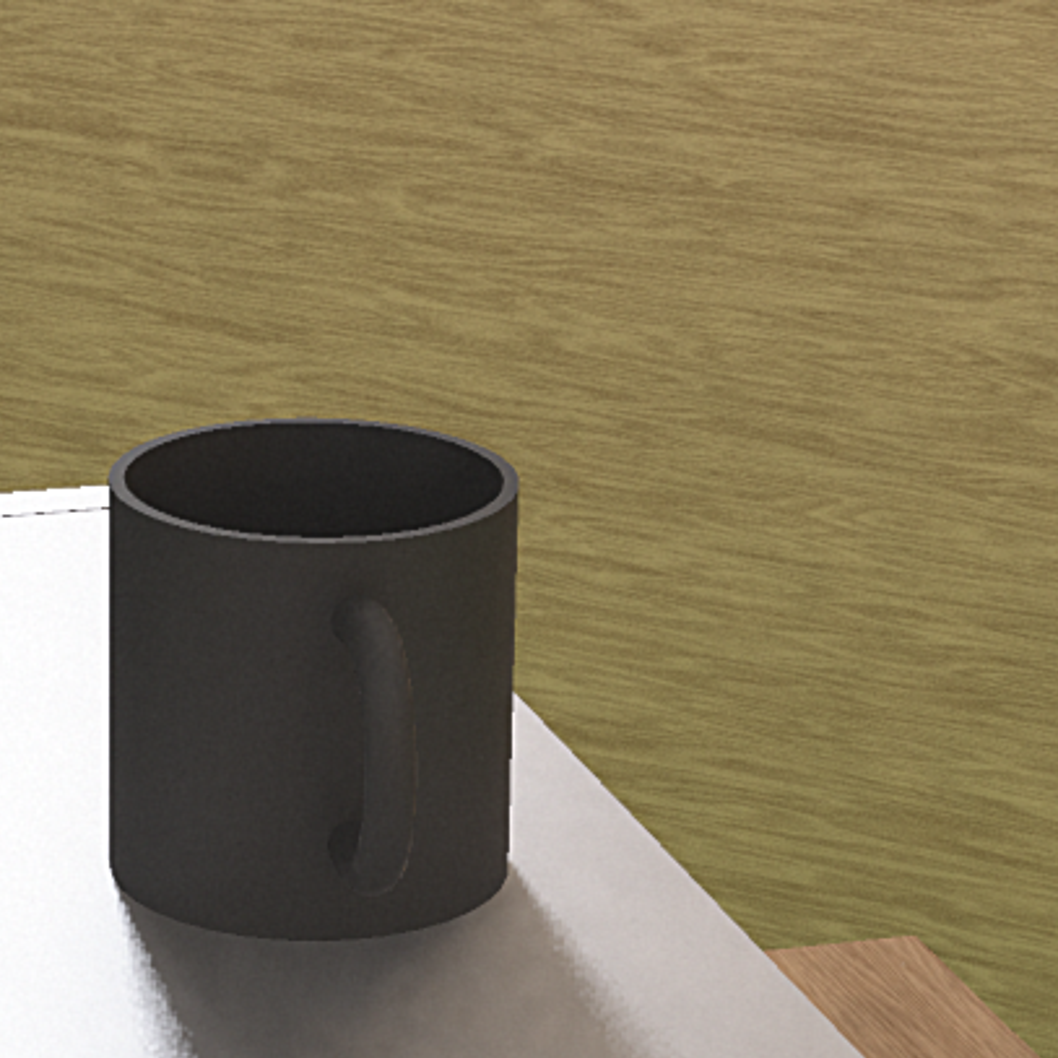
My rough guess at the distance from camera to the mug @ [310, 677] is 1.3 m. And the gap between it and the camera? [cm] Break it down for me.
Actual size: about 7.9 cm
Opposite edges: (110, 679), (513, 679)
Apparent size = 513 - 110 = 403 px
Focal length: about 4960 px
Distance from the camera = focal length * actual size / apparent size = 4960 * 7.9 / 403 = 97.2 cm
